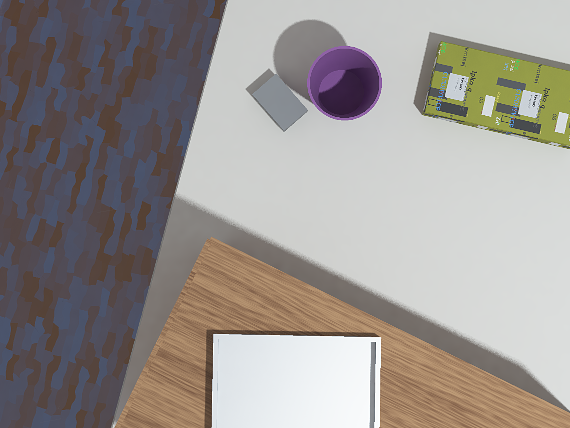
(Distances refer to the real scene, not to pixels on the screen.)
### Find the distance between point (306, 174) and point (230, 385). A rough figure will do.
around 0.4m

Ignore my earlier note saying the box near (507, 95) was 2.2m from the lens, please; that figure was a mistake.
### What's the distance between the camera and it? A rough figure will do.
around 2m

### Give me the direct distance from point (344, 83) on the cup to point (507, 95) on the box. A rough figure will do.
around 0.2m

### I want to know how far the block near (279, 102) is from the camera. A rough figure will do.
around 2m

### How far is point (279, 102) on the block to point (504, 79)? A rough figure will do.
around 0.3m

